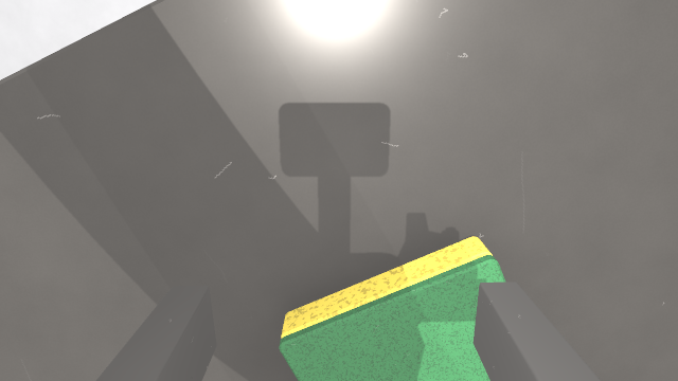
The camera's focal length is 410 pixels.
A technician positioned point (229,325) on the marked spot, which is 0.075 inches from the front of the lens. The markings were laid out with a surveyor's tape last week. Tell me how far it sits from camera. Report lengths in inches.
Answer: It looks closer to 8.3 inches, so I'd double-check that 0.075 inches.
